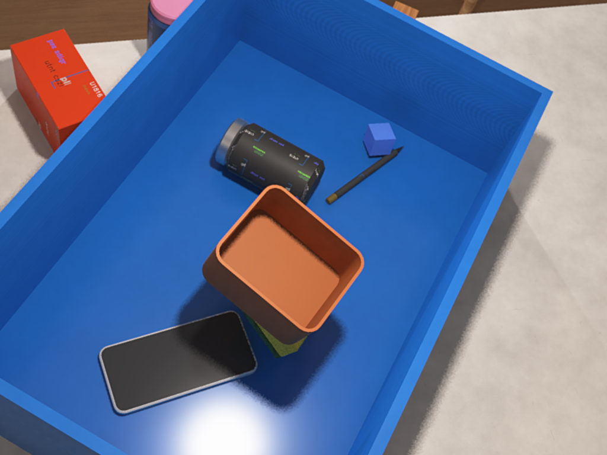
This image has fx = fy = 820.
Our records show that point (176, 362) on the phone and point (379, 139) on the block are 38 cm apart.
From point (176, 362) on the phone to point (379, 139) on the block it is 38 cm.
